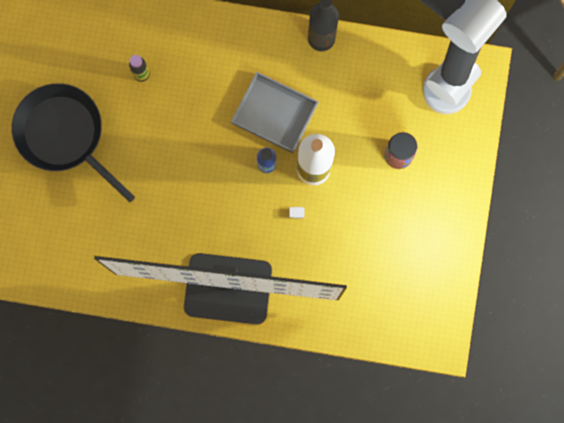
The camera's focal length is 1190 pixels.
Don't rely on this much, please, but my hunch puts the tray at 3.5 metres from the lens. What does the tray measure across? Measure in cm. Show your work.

Depth ≈ 319.1 cm
Opposite edges: (244, 97), (305, 127)
Apparent span = √((305 - 244)² + (127 - 97)²) = 68 px
True span = depth · apparent span / focal length = 319.1 · 68 / 1190 = 18.2 cm
